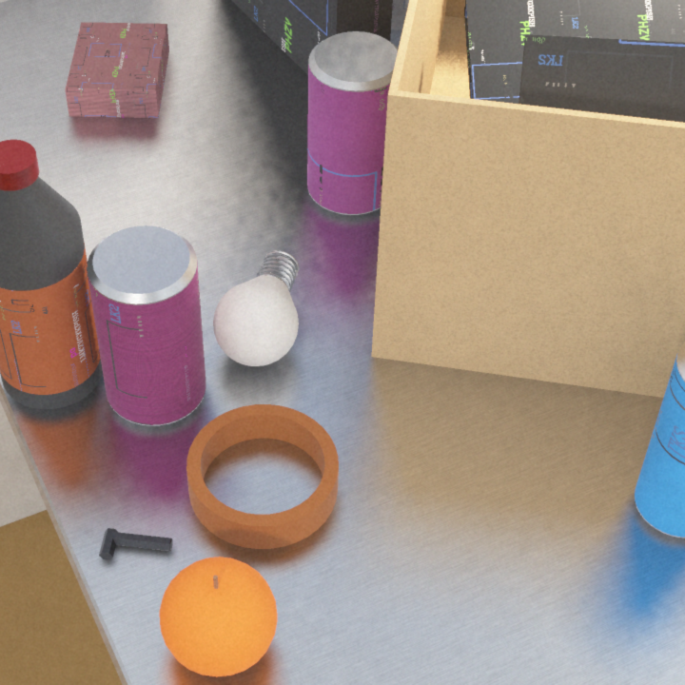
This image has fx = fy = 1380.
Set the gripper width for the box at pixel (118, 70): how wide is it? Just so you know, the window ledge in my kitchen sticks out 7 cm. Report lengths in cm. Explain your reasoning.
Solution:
Depth: about 110.3 cm
Edges: (71, 69), (166, 71)
Size in the image = sqrt((166 - 71)^2 + (71 - 69)^2) = 95 px
Actual size = depth * size in the image / focal length = 110.3 * 95 / 1380 = 7.6 cm
